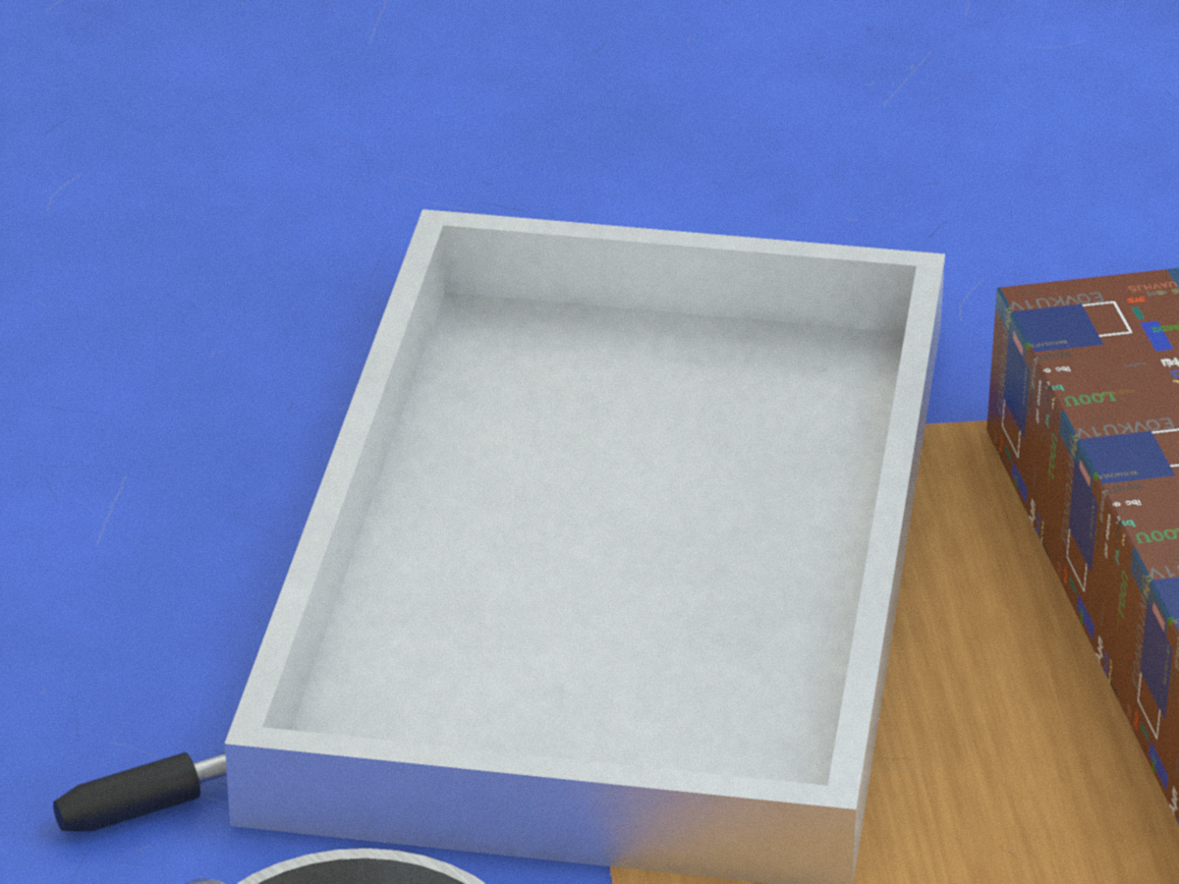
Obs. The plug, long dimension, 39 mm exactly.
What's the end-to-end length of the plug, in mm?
39 mm.
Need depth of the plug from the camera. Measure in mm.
That's 836 mm.
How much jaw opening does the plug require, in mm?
11 mm
